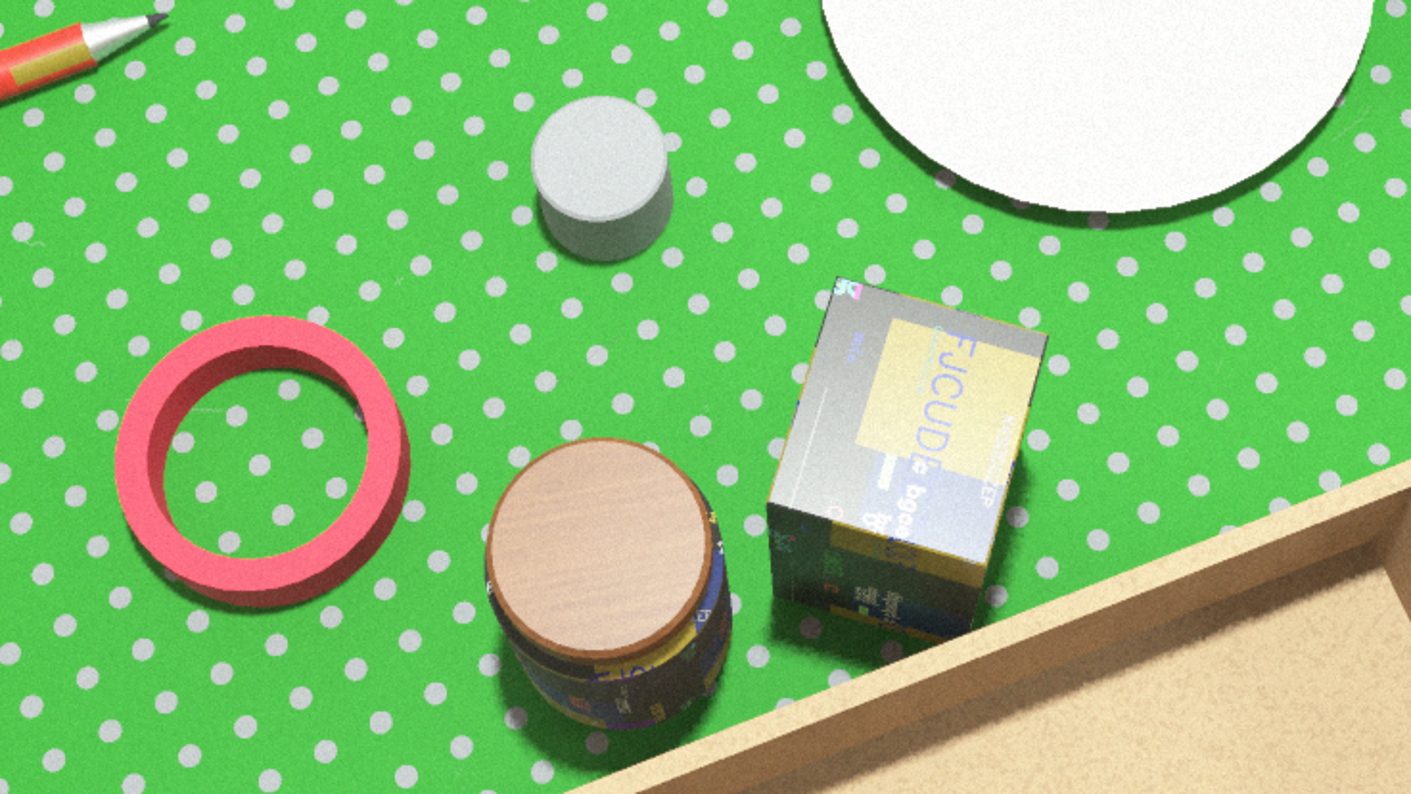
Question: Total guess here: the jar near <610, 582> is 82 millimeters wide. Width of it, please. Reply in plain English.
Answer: Somewhere near 71 millimeters.

